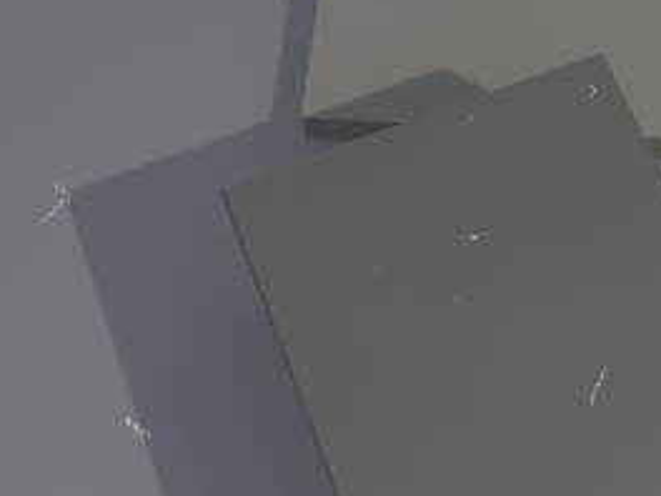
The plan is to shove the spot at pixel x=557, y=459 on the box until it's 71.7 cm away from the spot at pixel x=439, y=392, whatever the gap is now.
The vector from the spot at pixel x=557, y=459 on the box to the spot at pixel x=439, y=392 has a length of 1.9 cm.
